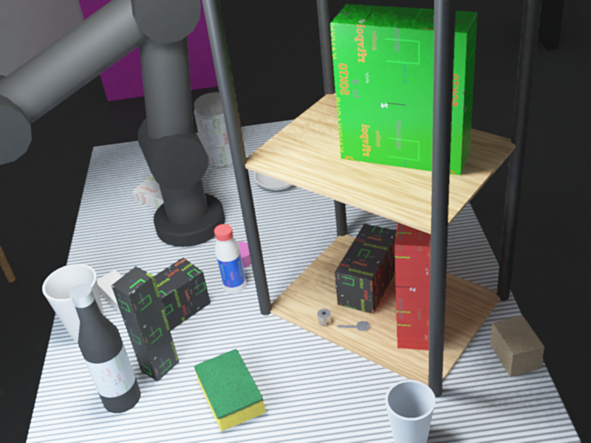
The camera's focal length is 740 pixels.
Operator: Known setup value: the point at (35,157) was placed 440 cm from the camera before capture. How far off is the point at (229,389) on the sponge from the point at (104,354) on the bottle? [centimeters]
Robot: 24.5 cm
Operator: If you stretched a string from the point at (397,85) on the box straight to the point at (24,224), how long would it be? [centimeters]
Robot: 310.7 cm
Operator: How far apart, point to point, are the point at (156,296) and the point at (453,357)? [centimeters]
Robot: 59.7 cm
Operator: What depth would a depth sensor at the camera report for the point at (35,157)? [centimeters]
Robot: 440 cm
